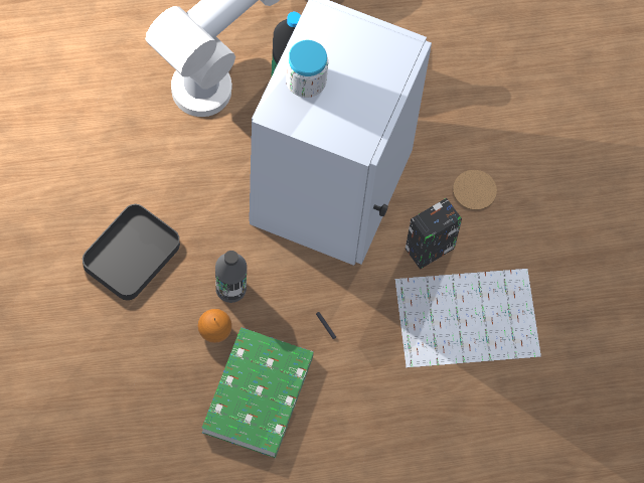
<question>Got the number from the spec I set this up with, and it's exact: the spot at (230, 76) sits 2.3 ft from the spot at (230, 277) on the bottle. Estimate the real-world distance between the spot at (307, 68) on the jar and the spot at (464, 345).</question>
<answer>Approx. 3.2 ft.</answer>
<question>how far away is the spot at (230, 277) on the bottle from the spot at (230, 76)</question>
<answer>2.3 ft.</answer>
